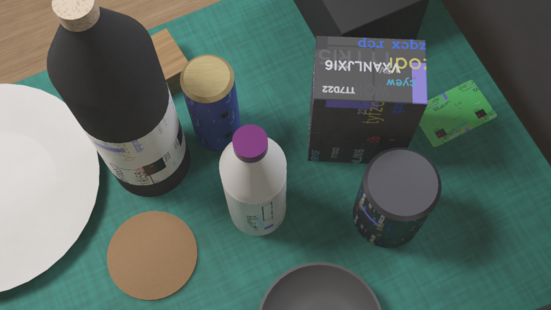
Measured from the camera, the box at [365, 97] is 620 millimeters away.
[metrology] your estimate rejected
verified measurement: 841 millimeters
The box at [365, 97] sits 841 millimeters from the camera.
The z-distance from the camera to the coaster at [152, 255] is 983 millimeters.
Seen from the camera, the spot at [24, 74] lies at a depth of 2503 millimeters.
